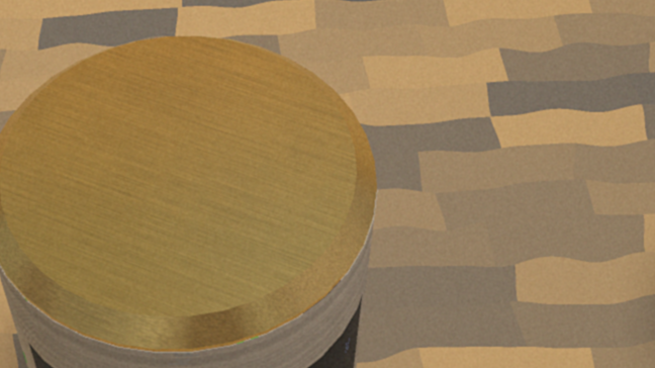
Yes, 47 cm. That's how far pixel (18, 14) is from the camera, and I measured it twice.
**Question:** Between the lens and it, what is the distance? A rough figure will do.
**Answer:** 47 cm.

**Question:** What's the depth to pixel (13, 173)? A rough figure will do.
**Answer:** 26 cm.

